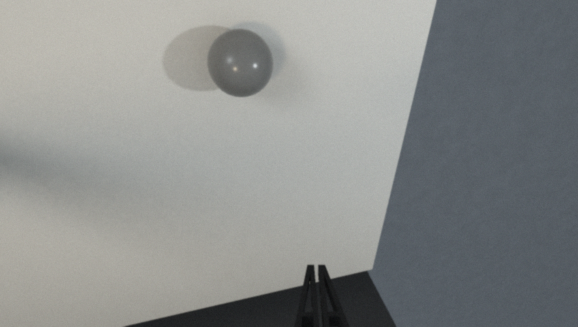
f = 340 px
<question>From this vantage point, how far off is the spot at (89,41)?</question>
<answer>about 32.7 centimetres</answer>
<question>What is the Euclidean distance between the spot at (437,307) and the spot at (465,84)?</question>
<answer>about 178.6 centimetres</answer>
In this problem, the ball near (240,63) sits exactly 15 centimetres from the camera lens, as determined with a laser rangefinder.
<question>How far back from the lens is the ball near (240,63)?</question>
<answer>15 centimetres</answer>
